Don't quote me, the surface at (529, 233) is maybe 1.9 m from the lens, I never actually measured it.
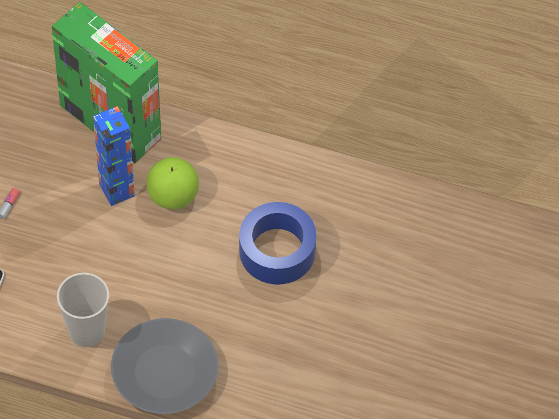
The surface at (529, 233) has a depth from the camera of 4 m.
